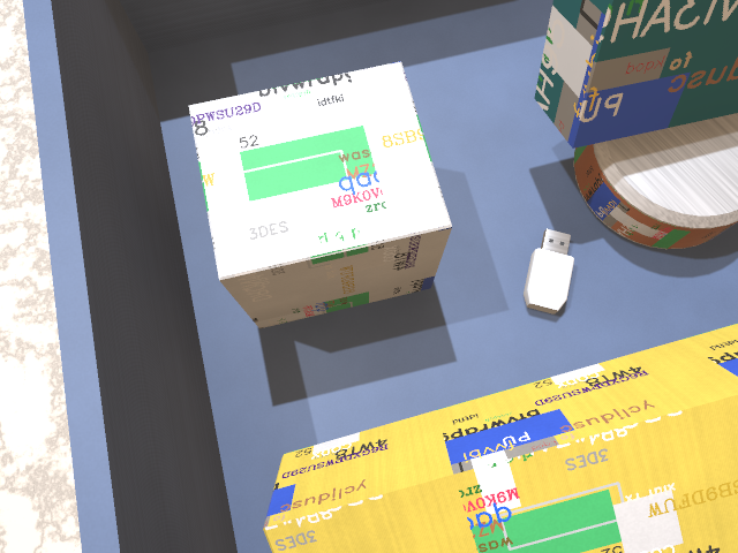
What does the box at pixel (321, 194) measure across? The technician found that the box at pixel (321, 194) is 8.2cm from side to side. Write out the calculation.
Actual size: about 8.2 cm (from the question)
Answer: 8.2 cm
